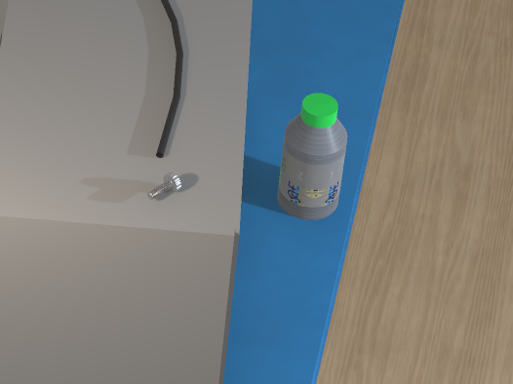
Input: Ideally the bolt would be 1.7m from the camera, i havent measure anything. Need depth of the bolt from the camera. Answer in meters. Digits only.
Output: 1.74
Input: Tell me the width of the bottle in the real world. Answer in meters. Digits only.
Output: 0.05
